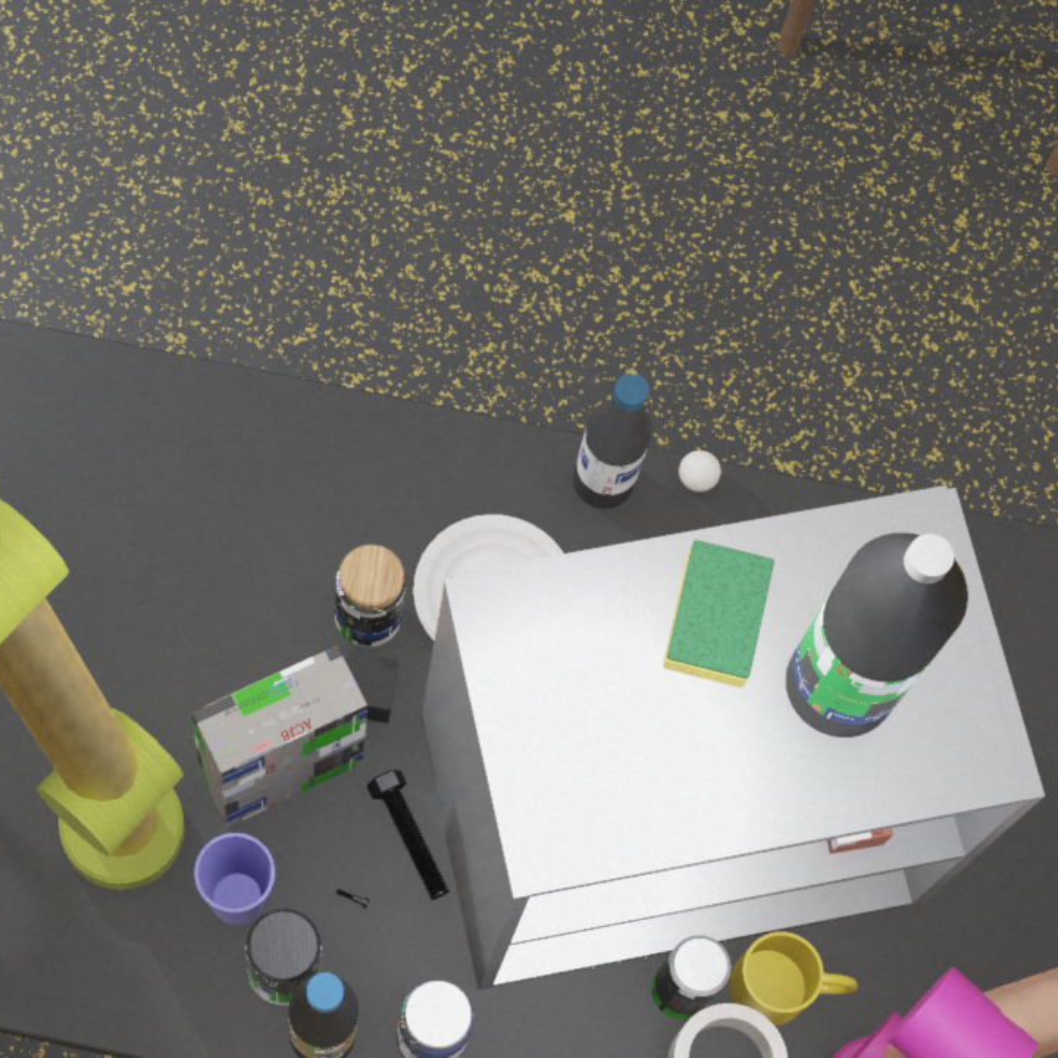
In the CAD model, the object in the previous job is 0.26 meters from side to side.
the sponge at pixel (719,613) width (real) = 0.07 meters.
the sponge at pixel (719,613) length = 0.11 meters.
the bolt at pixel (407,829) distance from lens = 2.41 meters.
